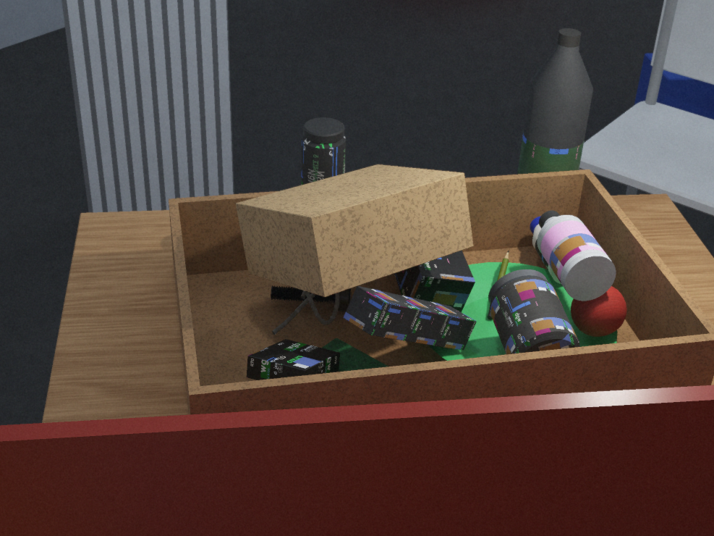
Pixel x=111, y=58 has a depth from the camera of 273.4 cm.
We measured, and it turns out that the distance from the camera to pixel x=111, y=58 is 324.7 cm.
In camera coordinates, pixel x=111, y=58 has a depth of 324.7 cm.
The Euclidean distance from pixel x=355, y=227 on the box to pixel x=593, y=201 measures 53.4 cm.
